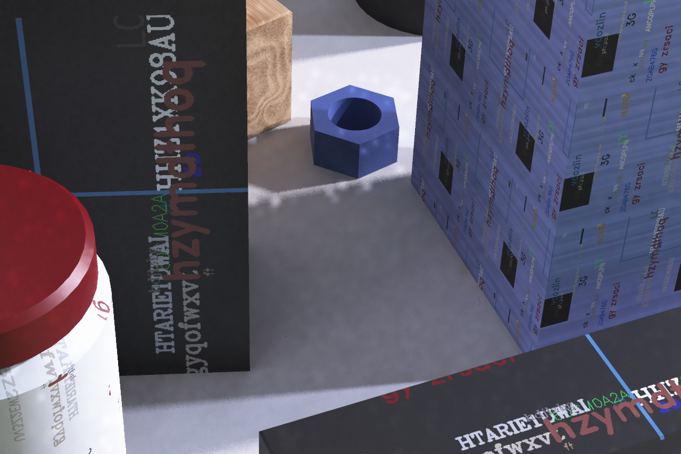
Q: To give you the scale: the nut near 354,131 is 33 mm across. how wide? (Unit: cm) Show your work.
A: Real span ≈ 3.3 cm, as given
So the width is 3.3 cm.
